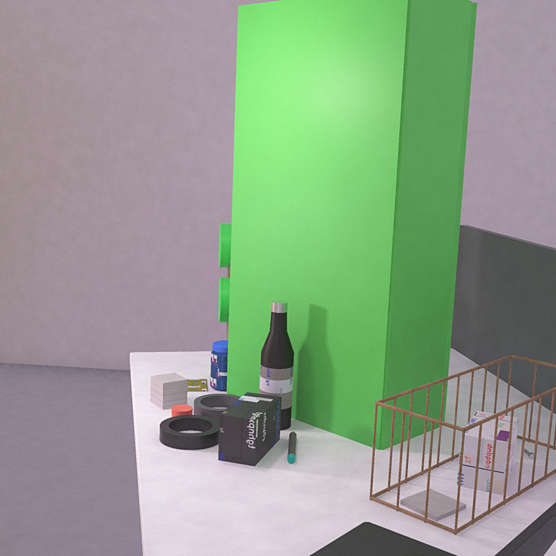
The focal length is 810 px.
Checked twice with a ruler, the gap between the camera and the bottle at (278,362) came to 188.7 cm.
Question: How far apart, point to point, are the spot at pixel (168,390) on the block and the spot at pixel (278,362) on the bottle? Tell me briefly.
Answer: 32.2 cm

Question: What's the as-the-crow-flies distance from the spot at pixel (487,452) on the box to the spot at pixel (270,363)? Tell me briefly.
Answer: I get 53.8 cm.

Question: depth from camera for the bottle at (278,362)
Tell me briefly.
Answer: The camera is 188.7 cm from the bottle at (278,362).

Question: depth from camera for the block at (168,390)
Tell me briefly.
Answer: The depth is 203 cm.

